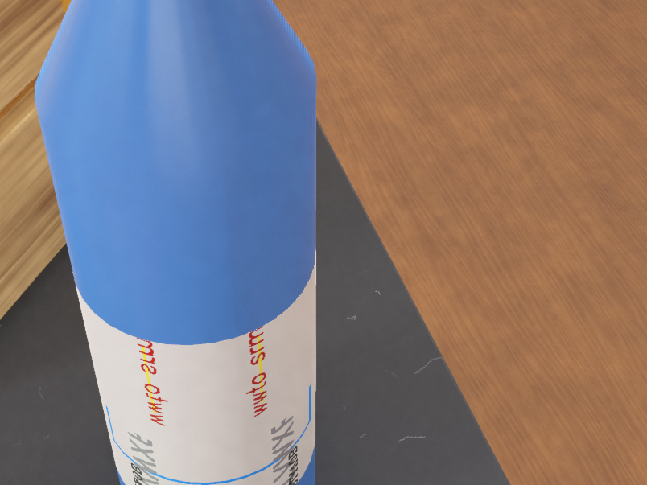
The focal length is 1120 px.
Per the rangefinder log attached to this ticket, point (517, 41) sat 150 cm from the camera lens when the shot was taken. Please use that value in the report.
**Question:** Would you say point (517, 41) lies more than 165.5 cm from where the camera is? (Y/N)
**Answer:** N.

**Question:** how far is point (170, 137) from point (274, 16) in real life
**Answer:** 4.2 cm.

